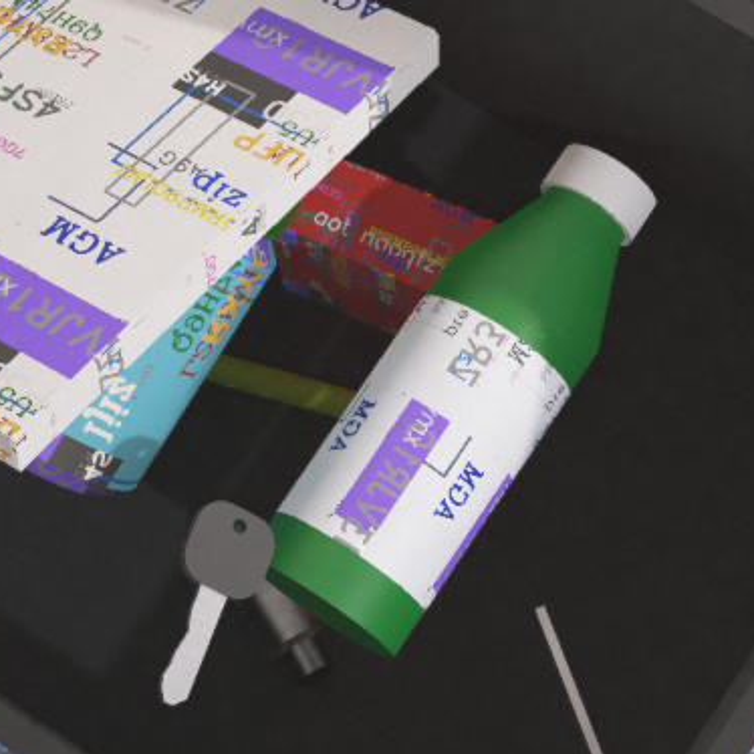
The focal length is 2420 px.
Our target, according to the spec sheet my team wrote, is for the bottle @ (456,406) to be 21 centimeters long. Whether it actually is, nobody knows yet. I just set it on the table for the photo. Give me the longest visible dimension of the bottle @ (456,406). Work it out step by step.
Depth ≈ 66.5 cm
Opposite edges: (315, 614), (617, 161)
Apparent size = √((617 - 315)² + (614 - 161)²) = 544 px
True size = depth × apparent size / focal length = 66.5 × 544 / 2420 = 14.9 cm
